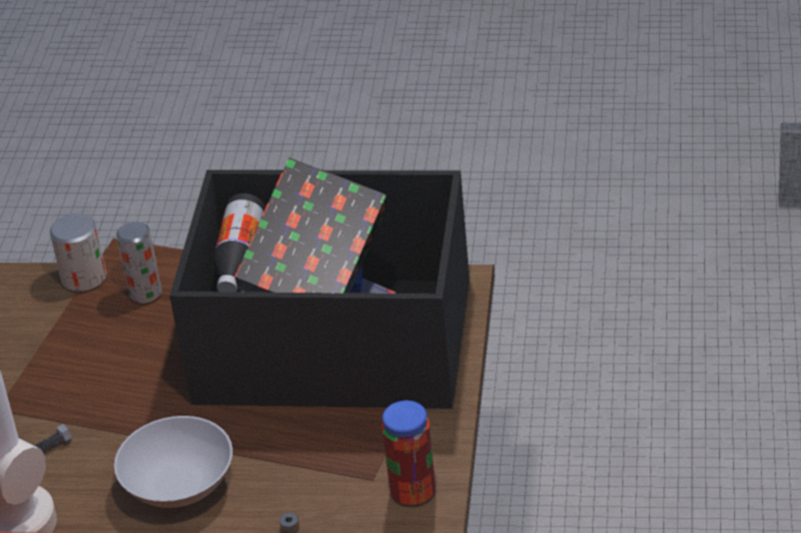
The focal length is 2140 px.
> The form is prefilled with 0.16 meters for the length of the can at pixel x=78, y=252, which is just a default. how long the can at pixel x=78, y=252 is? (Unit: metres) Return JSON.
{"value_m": 0.13}
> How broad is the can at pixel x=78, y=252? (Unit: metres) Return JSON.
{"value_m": 0.07}
